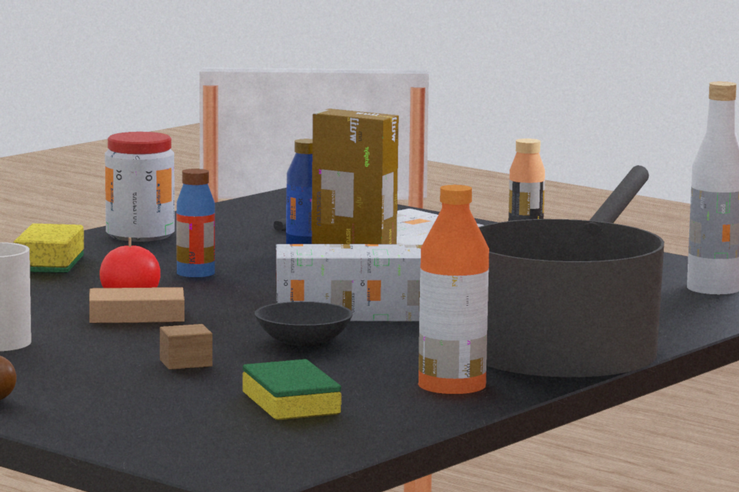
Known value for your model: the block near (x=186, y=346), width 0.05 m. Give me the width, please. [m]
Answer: 0.05
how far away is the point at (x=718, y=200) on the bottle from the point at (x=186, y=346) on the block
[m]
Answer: 0.66
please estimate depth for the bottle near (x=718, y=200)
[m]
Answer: 2.76
